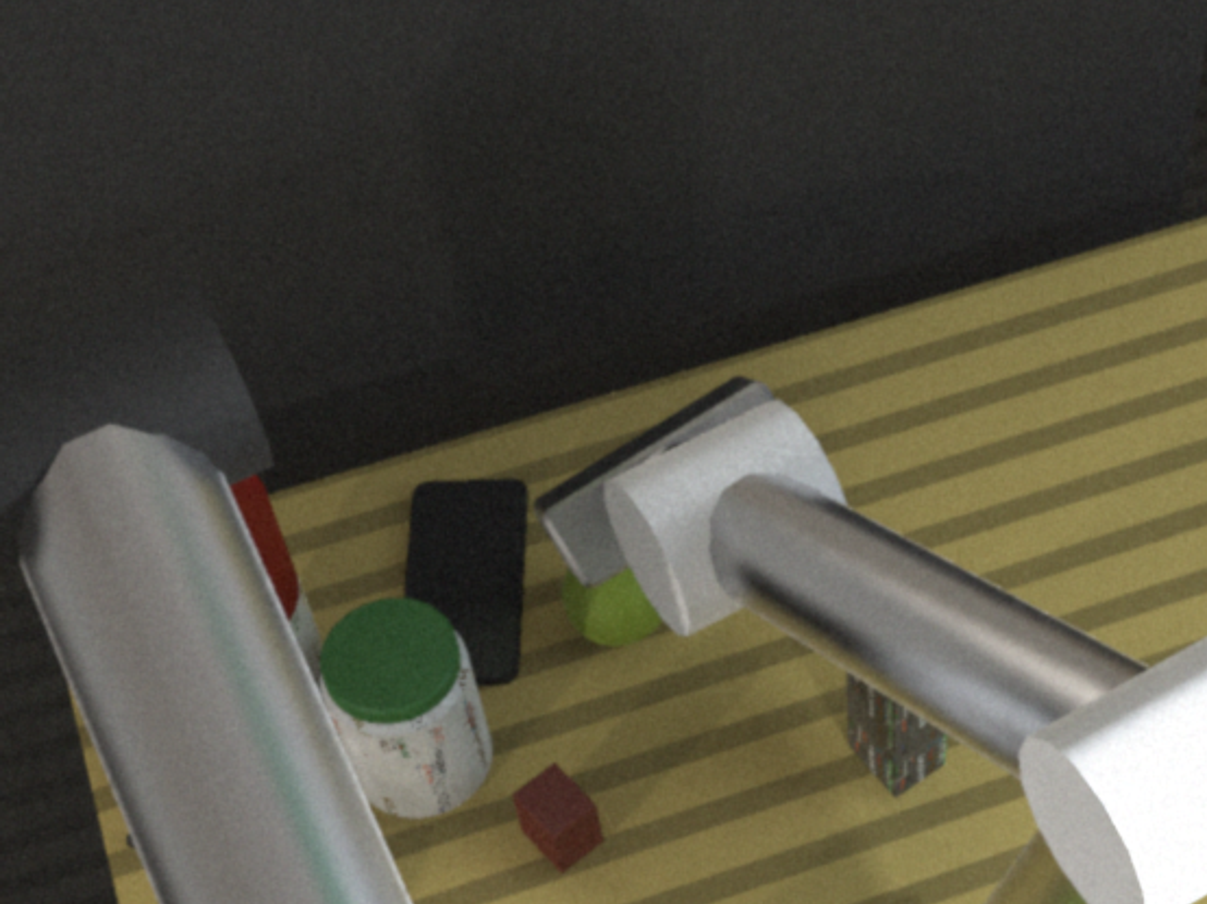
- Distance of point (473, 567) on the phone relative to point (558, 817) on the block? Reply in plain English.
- About 0.22 meters apart.
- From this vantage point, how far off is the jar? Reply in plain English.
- Looks like 1.35 meters.
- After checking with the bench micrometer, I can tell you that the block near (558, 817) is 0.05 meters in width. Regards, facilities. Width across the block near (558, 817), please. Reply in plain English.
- That's given as 0.05 meters.
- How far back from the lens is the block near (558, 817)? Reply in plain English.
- The depth is 1.27 meters.
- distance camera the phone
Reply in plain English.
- The camera is 1.41 meters from the phone.
